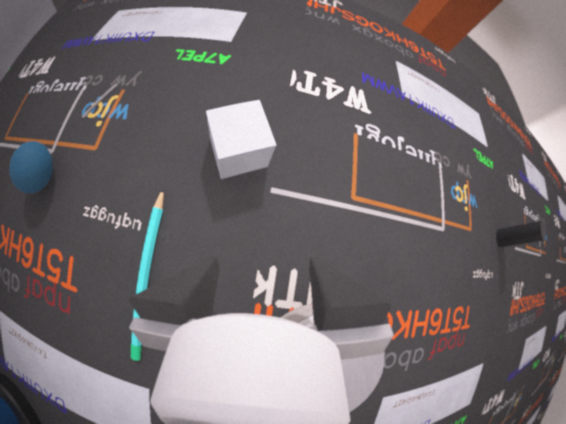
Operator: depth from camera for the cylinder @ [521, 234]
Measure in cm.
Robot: 17.9
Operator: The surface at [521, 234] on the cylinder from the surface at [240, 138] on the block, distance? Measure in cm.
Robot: 33.1
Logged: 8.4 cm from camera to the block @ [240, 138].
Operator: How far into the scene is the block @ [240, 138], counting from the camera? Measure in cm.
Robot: 8.4
